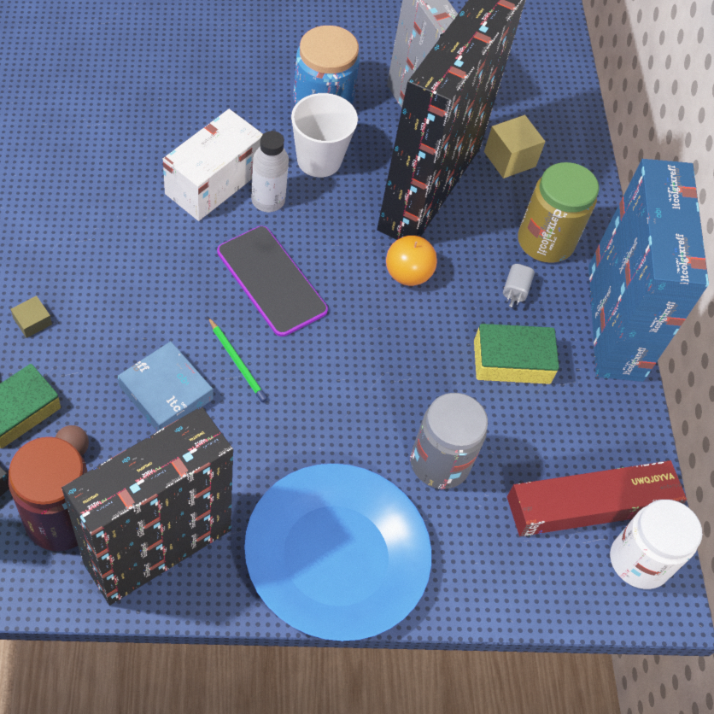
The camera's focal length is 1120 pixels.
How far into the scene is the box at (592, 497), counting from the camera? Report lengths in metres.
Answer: 1.24 meters
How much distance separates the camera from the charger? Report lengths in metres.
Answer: 1.4 meters
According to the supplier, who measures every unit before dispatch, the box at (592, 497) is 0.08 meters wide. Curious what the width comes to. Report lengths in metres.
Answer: 0.08 meters
